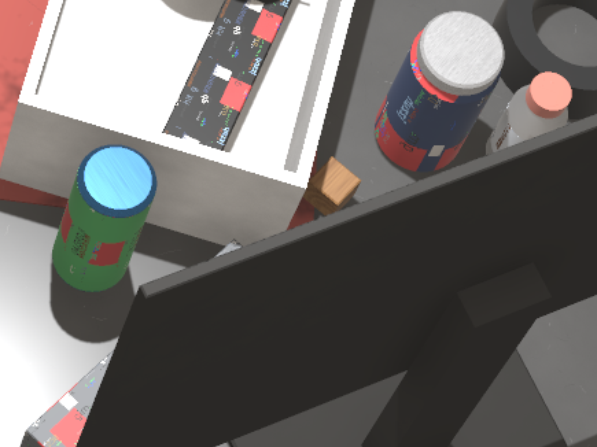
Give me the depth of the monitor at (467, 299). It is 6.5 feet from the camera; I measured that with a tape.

6.5 feet

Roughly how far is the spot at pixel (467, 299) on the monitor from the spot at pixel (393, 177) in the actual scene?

1.2 feet

